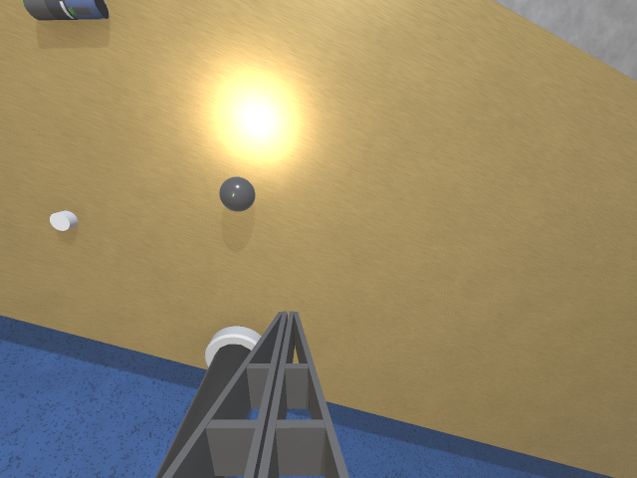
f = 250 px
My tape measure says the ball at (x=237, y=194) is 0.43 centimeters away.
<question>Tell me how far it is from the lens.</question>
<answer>About 27.2 centimeters, going by the photo. Is 0.43 centimeters a typo?</answer>
